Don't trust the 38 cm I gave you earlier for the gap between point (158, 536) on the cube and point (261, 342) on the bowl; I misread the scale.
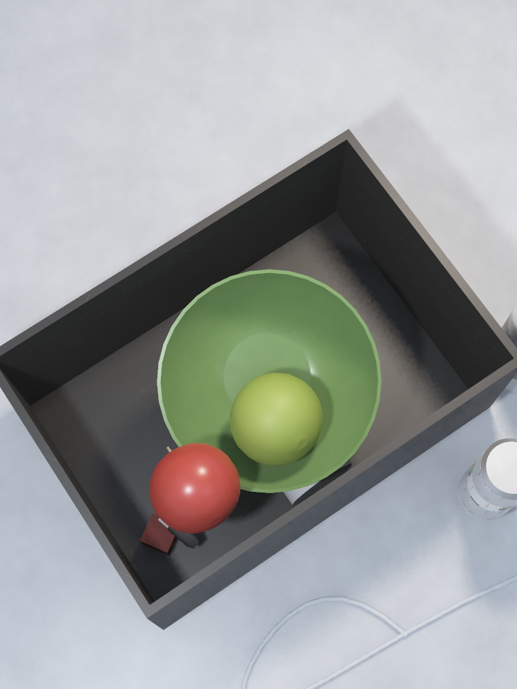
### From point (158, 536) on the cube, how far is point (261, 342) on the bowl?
20.4 cm

